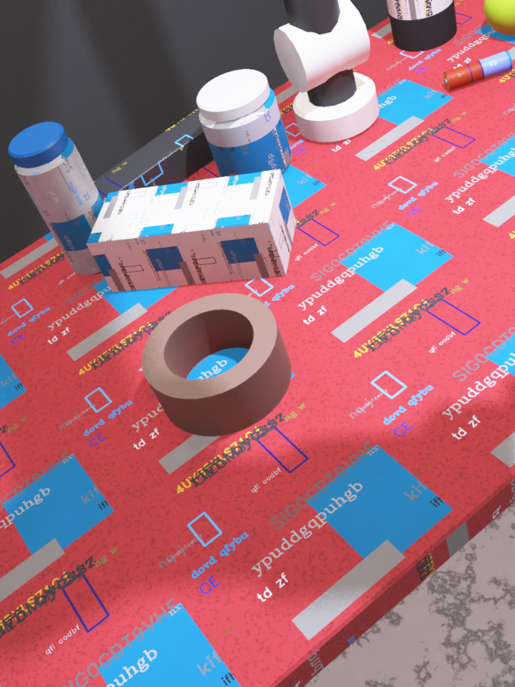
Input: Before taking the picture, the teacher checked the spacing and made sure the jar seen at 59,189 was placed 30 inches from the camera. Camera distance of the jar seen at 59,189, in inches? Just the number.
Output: 30
